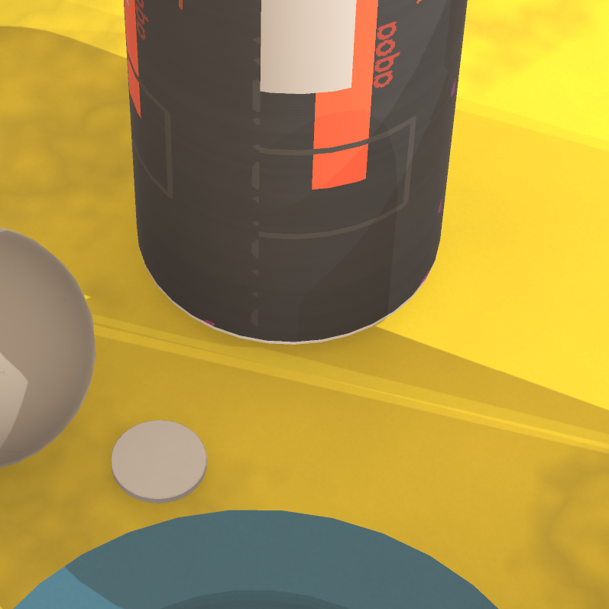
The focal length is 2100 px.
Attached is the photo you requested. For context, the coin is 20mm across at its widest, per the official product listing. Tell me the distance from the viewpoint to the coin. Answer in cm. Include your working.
Physical size ≈ 2.0 cm (from the question)
Endpoints: (111, 461), (206, 461)
Size in the image = 206 - 111 = 95 px
Depth = focal length · physical size / size in the image = 2100 · 2.0 / 95 = 44.2 cm
